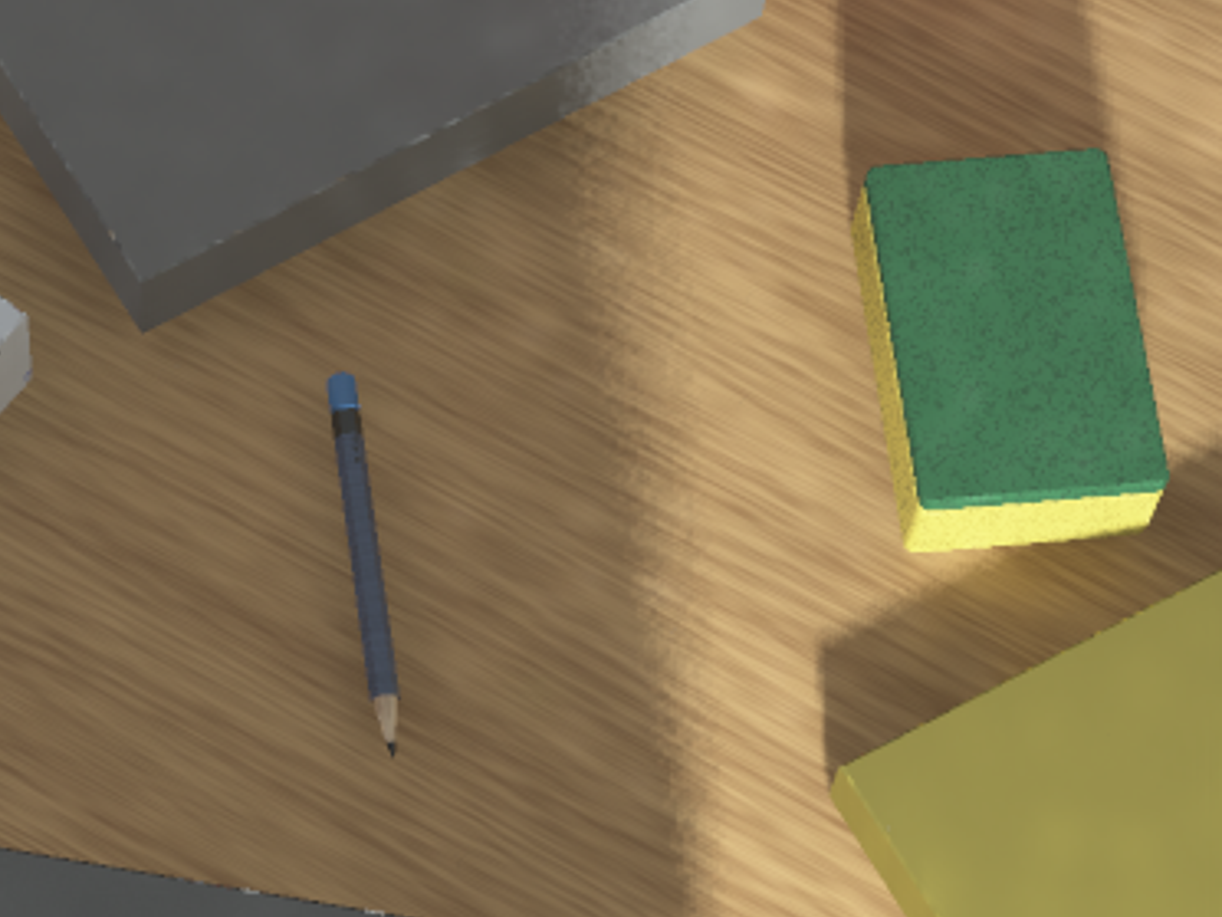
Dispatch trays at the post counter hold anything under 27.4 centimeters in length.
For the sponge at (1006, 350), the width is 6.9 centimeters.
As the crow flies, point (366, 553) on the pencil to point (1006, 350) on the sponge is 17.6 centimeters.
